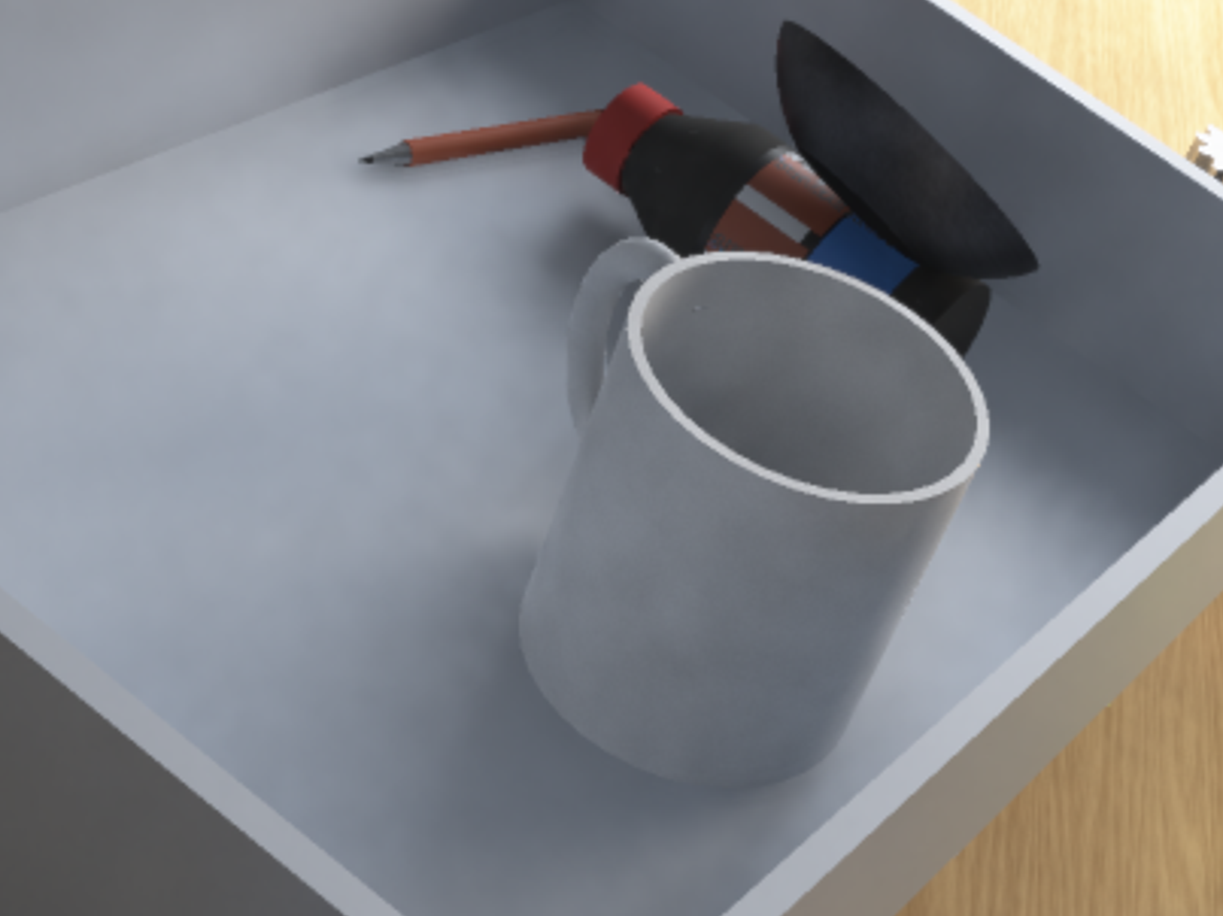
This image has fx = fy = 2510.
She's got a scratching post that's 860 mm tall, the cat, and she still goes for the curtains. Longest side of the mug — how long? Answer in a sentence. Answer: The overall length of the mug works out to 124 mm.
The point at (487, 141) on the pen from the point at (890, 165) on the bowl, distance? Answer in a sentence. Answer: The straight-line distance between the point at (487, 141) on the pen and the point at (890, 165) on the bowl is 161 mm.
